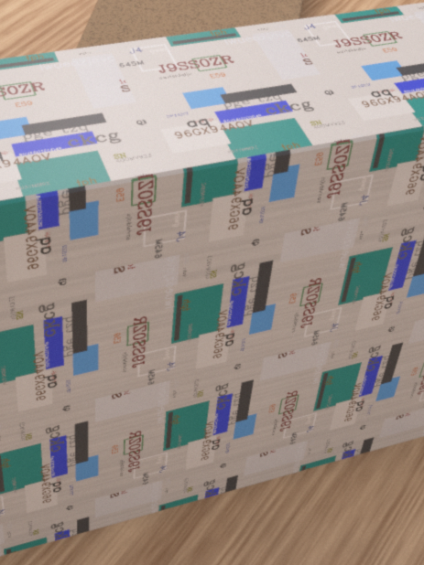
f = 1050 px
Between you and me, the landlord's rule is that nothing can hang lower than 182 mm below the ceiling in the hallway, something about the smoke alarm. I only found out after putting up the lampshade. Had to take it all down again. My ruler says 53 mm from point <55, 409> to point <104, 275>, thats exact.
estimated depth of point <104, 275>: 271 mm
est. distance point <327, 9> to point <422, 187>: 336 mm
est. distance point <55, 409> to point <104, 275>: 53 mm
